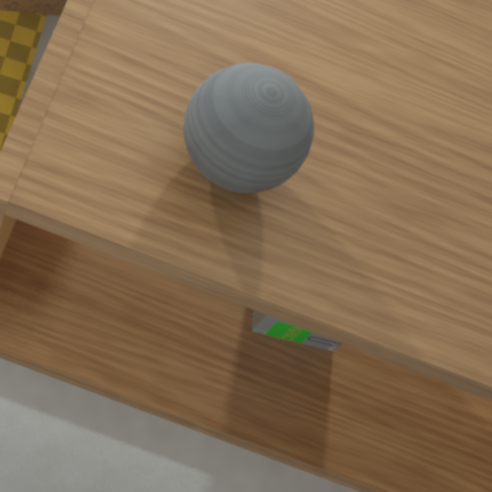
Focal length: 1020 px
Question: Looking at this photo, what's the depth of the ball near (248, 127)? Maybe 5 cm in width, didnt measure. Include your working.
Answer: Real size ≈ 6.4 cm
Opposite edges: (183, 127), (313, 127)
Size in the image = 313 - 183 = 130 px
Depth = focal length × real size / size in the image = 1020 × 6.4 / 130 = 50.2 cm
